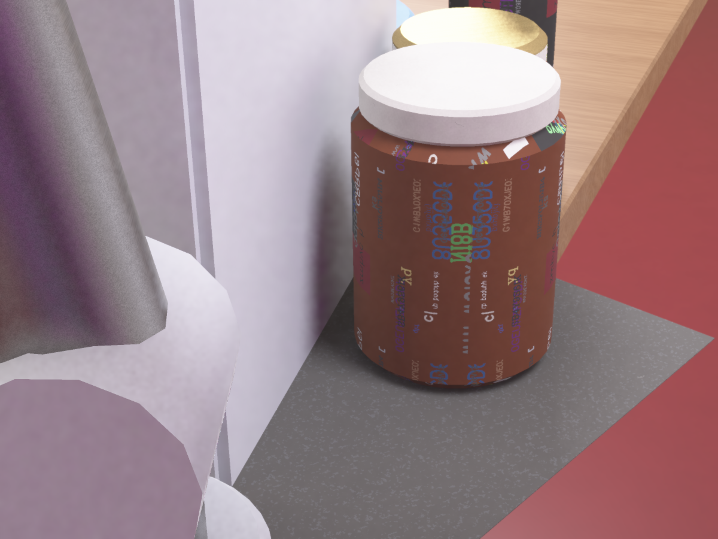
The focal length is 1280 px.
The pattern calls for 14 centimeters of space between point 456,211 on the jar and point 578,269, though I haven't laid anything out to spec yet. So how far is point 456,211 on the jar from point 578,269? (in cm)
185.2
